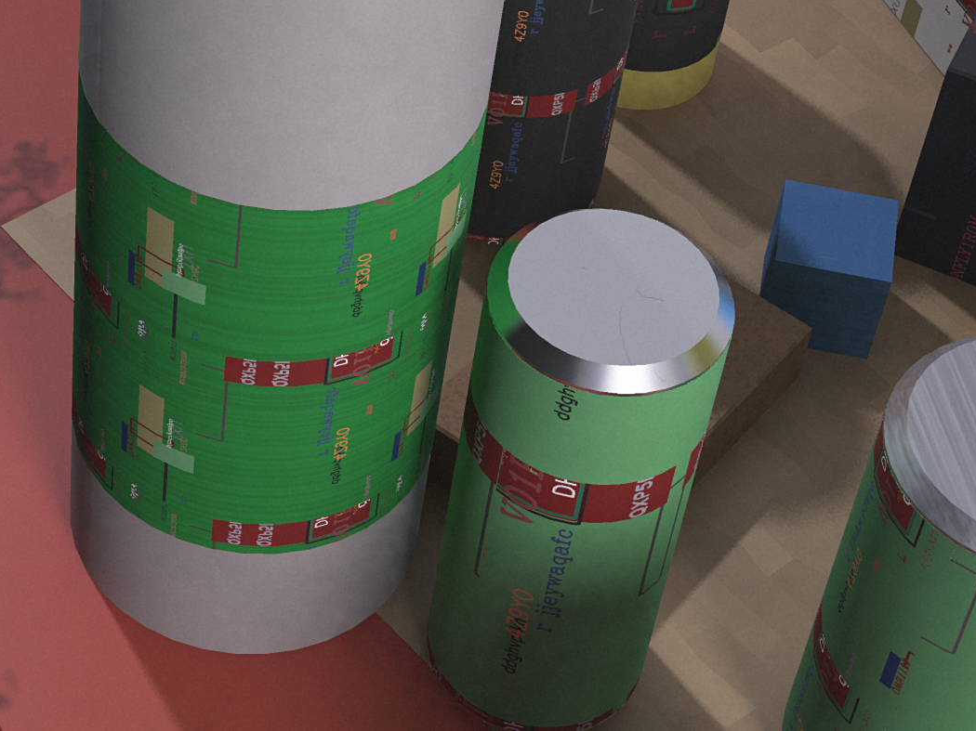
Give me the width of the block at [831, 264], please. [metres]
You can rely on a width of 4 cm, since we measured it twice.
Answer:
0.04 m.
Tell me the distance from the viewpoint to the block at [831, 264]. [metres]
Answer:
Around 0.901 m.
